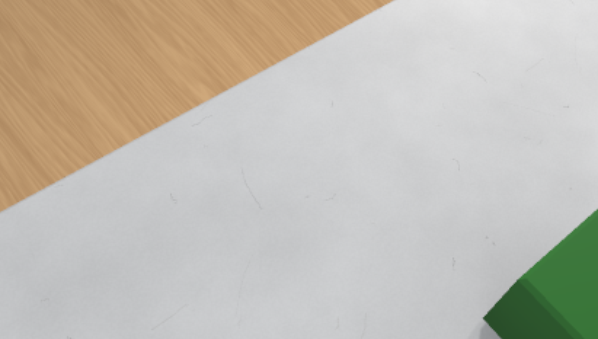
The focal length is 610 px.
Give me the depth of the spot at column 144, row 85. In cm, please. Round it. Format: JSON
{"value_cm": 125}

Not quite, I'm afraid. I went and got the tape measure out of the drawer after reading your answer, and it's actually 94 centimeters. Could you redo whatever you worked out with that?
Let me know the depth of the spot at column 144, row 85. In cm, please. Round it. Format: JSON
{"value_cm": 94}

